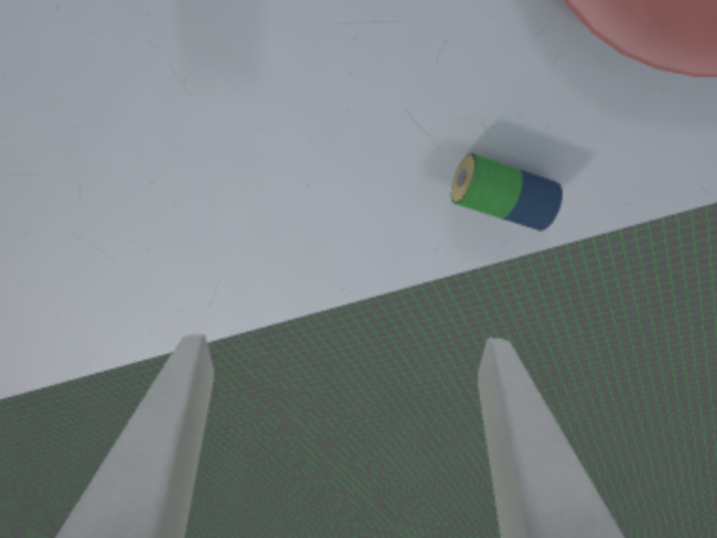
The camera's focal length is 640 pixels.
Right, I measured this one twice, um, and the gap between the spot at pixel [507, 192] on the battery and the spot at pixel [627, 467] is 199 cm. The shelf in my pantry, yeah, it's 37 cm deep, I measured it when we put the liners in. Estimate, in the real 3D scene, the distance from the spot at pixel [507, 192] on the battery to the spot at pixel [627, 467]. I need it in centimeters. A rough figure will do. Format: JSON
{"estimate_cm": 199}
